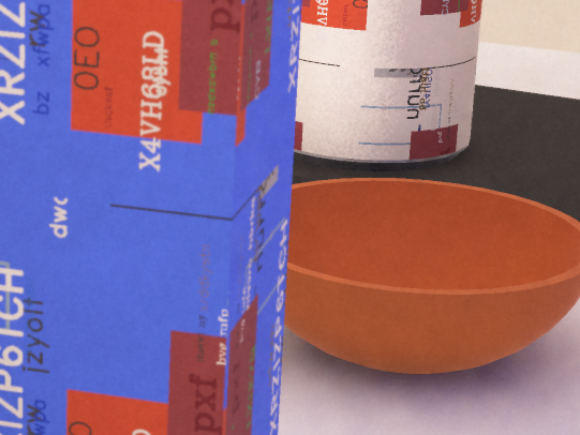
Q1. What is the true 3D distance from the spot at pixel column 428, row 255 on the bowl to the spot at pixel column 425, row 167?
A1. 0.11m

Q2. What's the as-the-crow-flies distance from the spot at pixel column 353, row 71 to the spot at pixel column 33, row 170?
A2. 0.337m

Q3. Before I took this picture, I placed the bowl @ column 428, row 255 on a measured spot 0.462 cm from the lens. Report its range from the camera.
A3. I think there's been a mix-up: it looks like 0.462m, not 0.462 cm.

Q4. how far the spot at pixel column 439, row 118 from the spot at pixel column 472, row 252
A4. 0.11m

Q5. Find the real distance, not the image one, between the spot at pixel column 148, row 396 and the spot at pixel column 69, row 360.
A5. 0.012m

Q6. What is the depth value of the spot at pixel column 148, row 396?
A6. 0.224m

